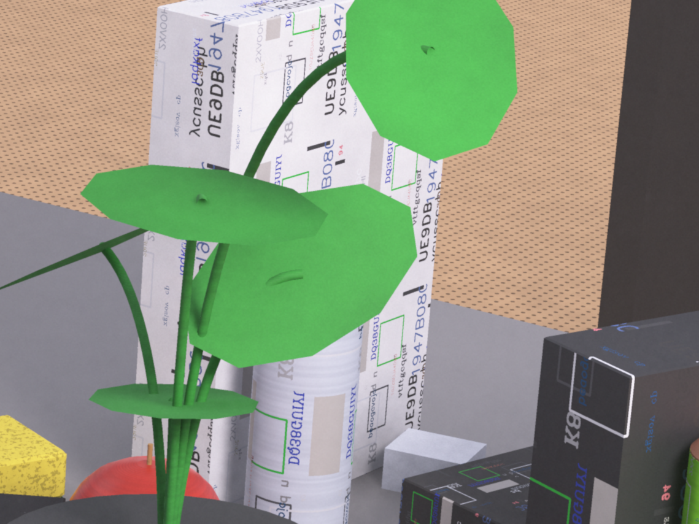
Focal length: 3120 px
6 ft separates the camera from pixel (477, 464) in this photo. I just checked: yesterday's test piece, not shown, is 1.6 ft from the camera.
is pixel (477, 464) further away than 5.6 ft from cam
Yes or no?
Yes
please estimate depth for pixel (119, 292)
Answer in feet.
Roughly 7.6 ft
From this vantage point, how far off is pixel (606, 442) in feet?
Roughly 5.3 ft
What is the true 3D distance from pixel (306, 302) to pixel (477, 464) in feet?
Roughly 1.4 ft
